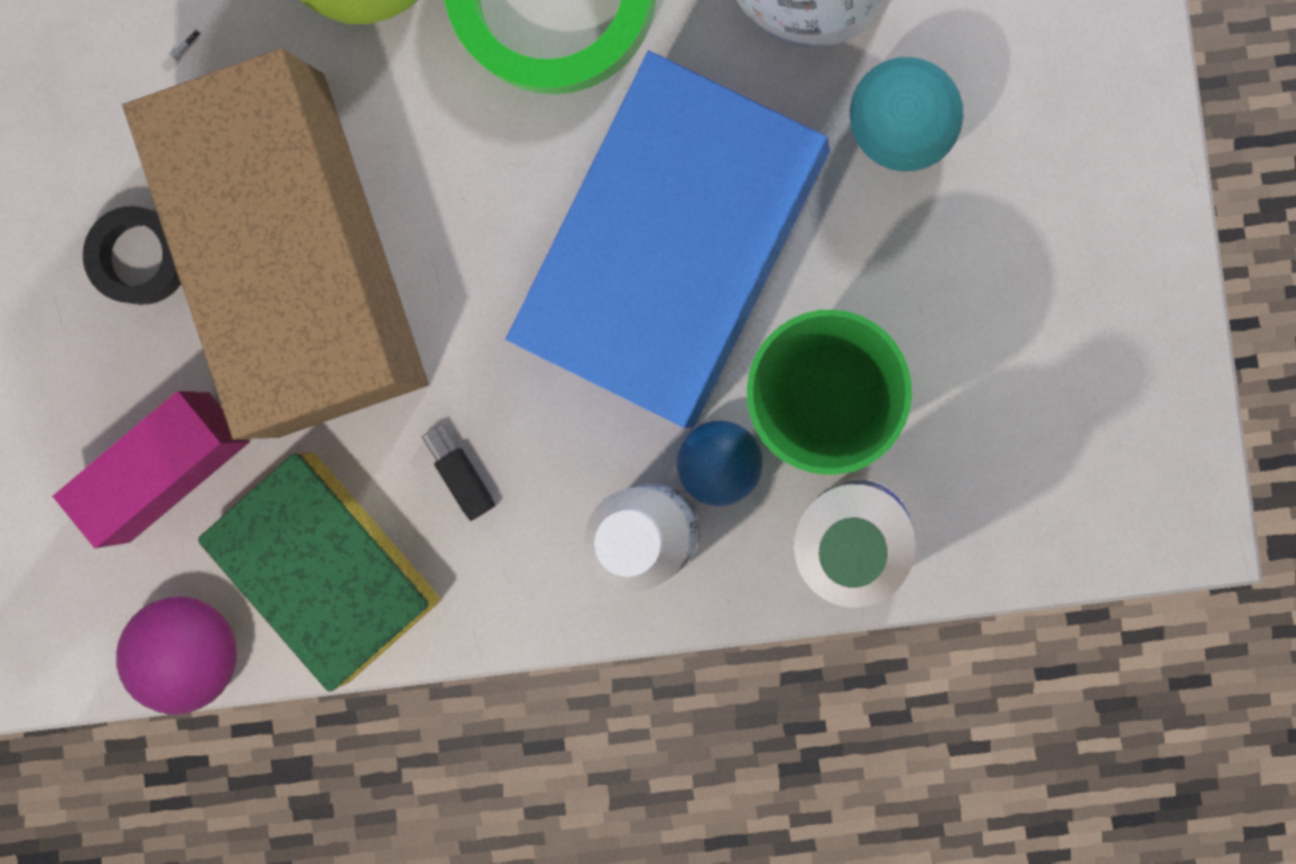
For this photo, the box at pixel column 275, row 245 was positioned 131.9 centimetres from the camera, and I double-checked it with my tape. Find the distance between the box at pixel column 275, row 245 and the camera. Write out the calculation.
Distance ~ 131.9 cm, as given
No estimate is needed, so the answer is 131.9 cm.
